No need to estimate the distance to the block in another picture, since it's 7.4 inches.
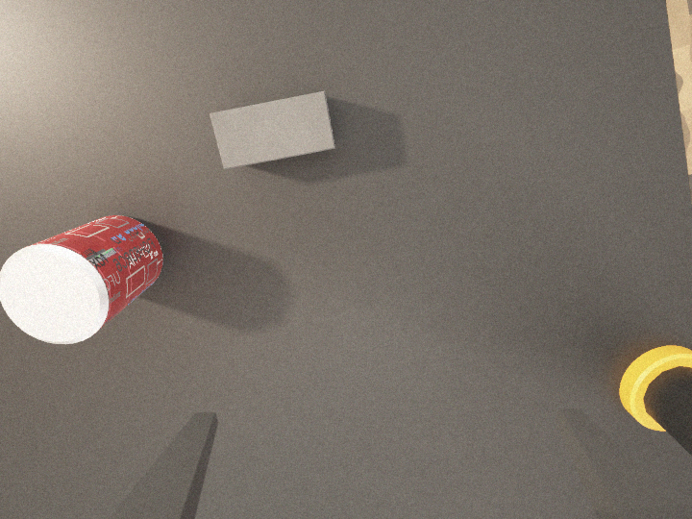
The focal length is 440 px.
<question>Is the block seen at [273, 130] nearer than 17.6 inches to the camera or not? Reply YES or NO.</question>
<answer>YES.</answer>
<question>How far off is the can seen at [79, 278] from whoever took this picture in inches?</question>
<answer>That's 11.7 inches.</answer>
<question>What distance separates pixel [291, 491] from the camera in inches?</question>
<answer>Close to 19.2 inches.</answer>
